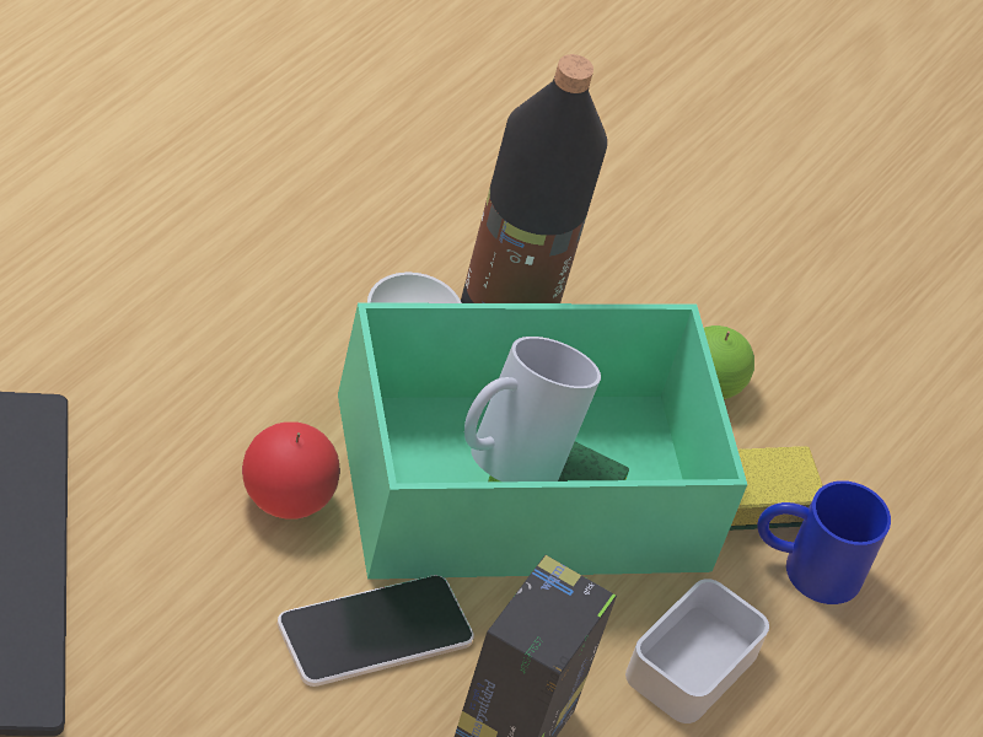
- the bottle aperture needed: 0.08 m
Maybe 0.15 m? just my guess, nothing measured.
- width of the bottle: 0.08 m
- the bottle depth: 2.28 m
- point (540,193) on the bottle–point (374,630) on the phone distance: 0.4 m
